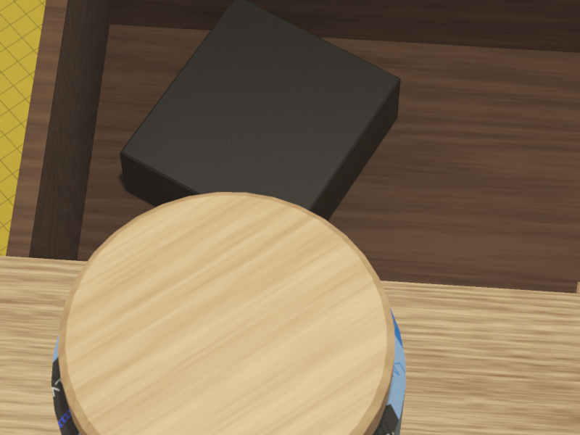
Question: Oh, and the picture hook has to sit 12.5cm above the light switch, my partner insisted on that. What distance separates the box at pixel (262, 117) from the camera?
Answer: around 79.9cm

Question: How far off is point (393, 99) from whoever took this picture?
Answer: around 81.4cm

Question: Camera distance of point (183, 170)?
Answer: around 78.8cm

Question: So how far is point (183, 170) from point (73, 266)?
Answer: around 14.7cm

